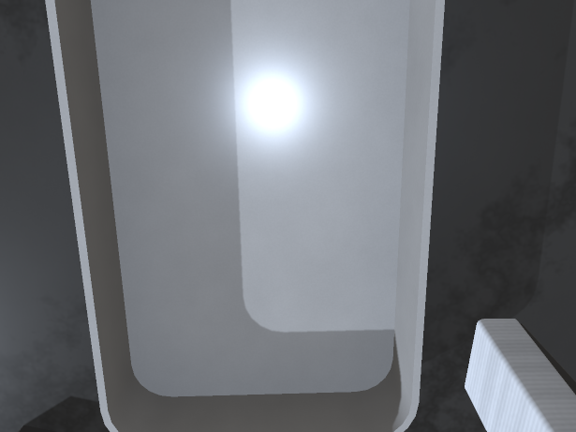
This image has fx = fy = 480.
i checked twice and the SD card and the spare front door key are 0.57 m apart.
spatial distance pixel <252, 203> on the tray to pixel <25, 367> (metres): 0.144
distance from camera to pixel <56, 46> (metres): 0.17
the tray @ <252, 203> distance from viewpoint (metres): 0.222
